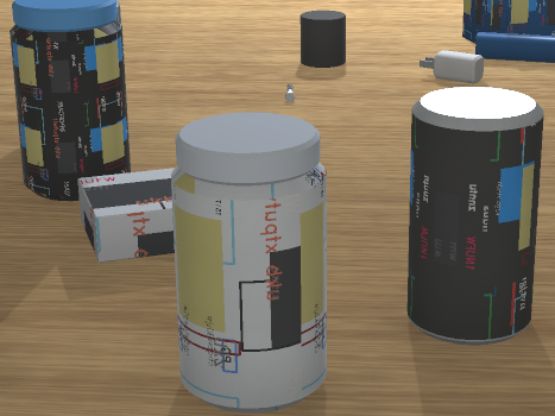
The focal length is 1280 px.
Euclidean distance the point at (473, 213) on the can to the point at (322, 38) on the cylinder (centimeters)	58
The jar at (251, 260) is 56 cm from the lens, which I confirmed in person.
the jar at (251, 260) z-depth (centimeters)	56
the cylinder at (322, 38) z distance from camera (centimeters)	117
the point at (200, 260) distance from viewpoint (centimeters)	57
